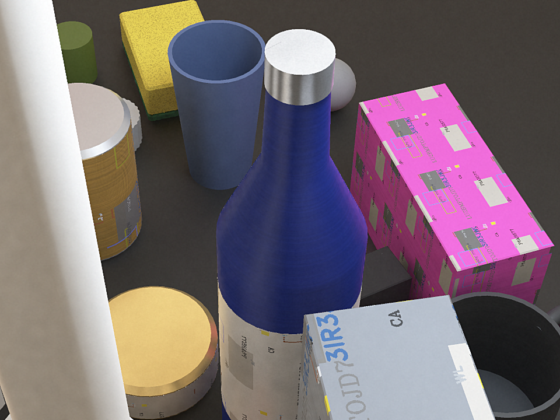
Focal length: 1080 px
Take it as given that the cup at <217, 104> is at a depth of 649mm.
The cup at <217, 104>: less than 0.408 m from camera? Nope
